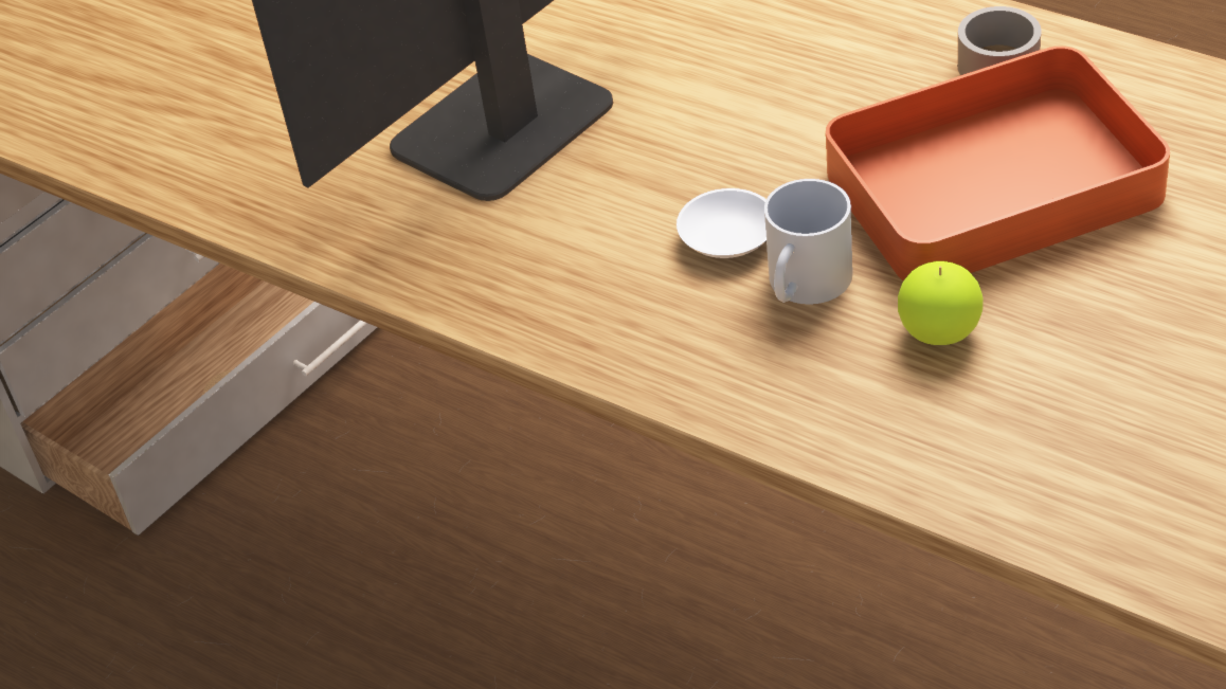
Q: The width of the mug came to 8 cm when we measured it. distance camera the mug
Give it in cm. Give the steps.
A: Physical size ≈ 8.0 cm (your figure)
Opposite edges: (766, 242), (850, 239)
Size in pixels = sqrt((850 - 766)^2 + (242 - 239)^2) = 84 px
Focal length ≈ 2100 px
Distance = focal length * physical size / size in pixels = 2100 * 8.0 / 84 = 200.0 cm
